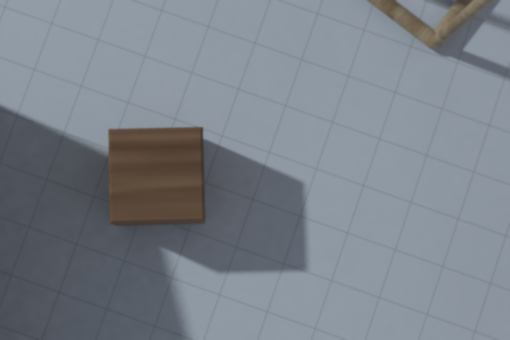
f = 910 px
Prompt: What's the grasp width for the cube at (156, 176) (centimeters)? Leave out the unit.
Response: 2.8

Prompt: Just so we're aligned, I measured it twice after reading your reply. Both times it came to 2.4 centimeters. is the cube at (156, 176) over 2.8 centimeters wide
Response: No.

